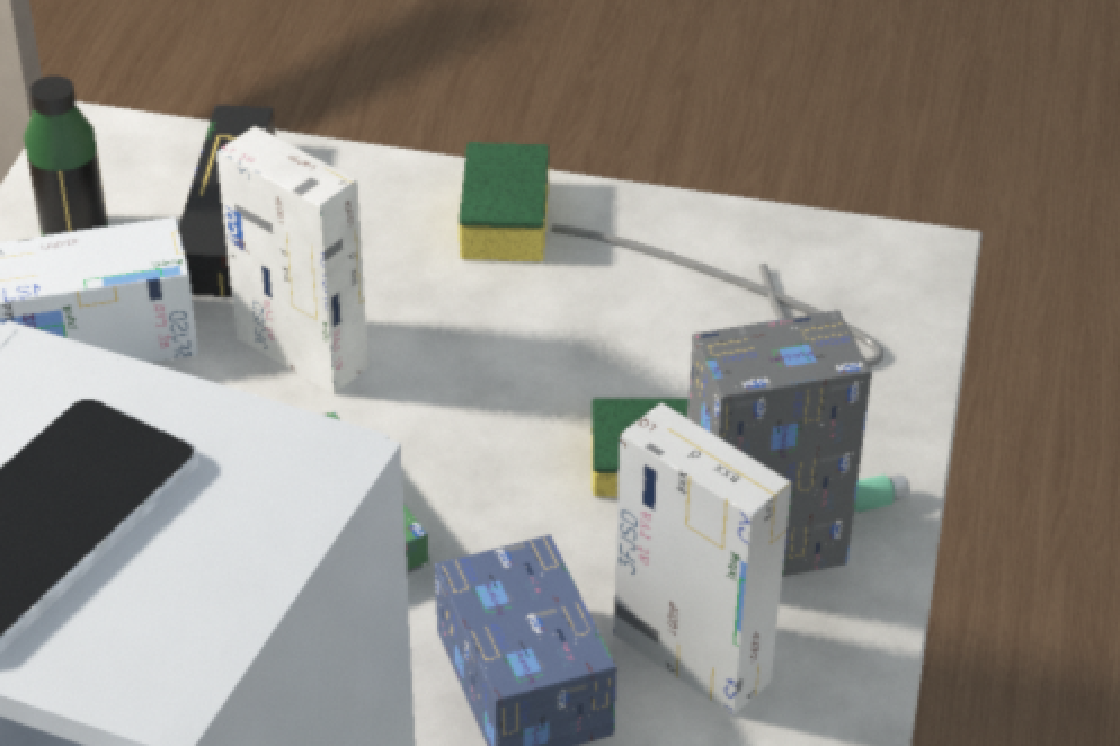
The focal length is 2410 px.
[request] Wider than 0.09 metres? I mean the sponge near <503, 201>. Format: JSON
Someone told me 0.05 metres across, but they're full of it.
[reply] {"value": false}
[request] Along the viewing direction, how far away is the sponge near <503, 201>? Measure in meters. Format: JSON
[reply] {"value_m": 1.75}
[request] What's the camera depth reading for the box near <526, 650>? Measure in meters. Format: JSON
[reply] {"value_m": 1.4}
